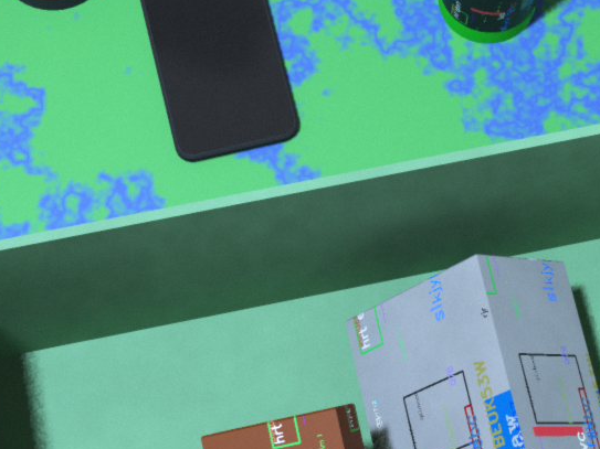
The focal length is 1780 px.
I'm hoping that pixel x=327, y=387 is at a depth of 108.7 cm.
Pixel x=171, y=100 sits 99.8 cm from the camera.
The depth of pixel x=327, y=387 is 94.8 cm.
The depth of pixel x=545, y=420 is 83.8 cm.
